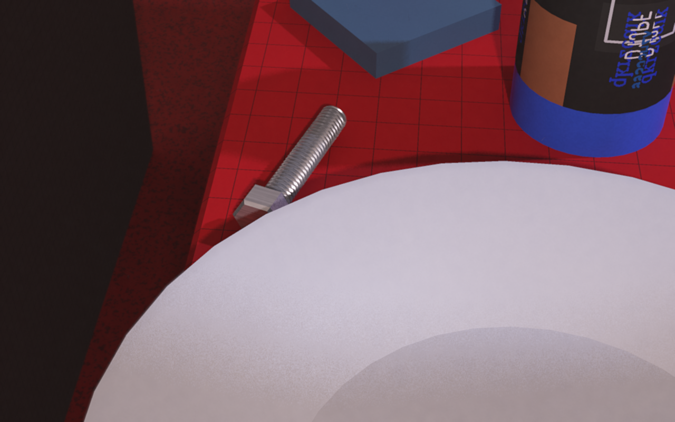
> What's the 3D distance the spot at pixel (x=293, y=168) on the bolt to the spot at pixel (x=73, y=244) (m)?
Roughly 0.834 metres.
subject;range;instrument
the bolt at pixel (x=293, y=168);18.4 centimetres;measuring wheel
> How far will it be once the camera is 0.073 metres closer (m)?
0.111 metres.
